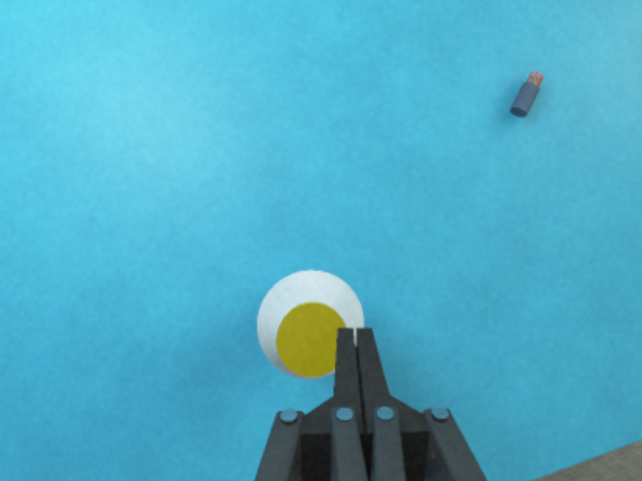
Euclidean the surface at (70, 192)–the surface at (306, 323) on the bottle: 0.29 m
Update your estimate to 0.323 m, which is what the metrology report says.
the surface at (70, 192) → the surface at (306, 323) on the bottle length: 0.323 m
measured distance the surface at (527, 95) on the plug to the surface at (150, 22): 0.393 m
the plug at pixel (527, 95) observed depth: 0.412 m
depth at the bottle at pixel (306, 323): 0.194 m
